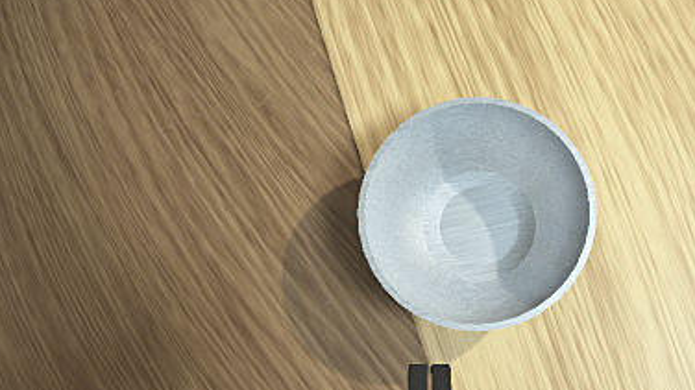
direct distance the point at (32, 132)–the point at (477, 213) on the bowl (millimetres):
312
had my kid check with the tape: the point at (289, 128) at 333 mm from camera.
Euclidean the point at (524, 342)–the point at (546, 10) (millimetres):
180
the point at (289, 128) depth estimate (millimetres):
333
